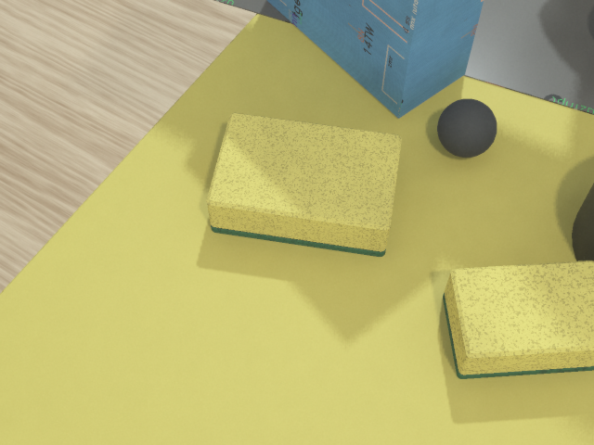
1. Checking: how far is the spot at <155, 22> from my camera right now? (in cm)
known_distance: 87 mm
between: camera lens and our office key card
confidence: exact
156.7 cm
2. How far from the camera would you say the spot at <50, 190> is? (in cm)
136.5 cm
